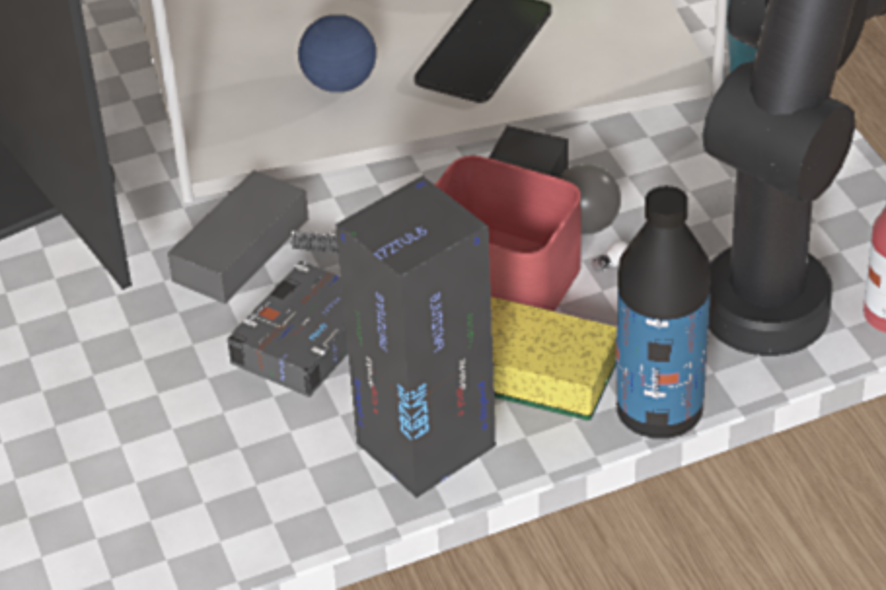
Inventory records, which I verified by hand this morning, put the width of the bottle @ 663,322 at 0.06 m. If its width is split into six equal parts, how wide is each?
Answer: 0.01 m.
